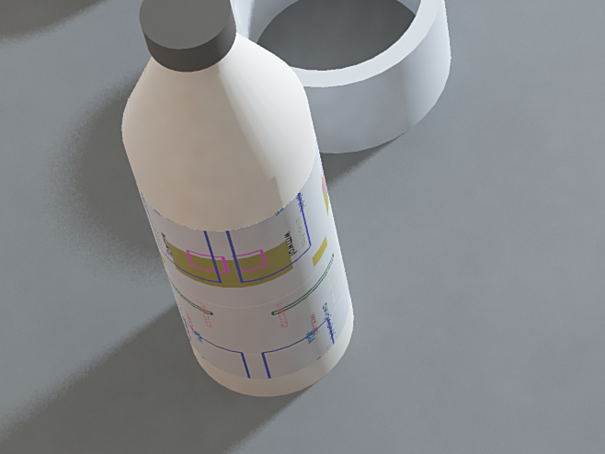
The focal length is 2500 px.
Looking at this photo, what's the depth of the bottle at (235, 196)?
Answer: 84.5 centimetres
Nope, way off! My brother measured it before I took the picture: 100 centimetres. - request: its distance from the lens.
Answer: 100 centimetres
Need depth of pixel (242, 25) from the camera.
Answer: 121.6 centimetres
